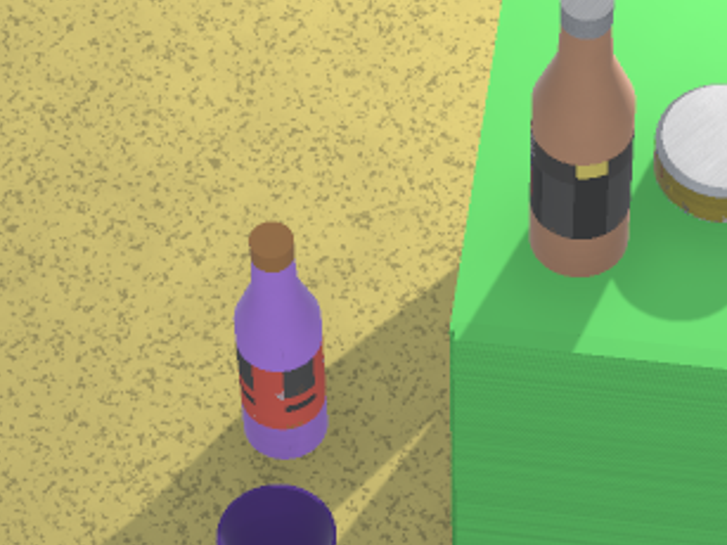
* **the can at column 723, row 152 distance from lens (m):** 2.3
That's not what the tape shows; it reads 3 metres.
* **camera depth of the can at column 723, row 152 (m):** 3
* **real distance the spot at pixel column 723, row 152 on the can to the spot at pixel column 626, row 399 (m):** 0.2
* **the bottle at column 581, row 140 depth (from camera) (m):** 2.8
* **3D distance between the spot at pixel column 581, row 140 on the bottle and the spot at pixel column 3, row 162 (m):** 1
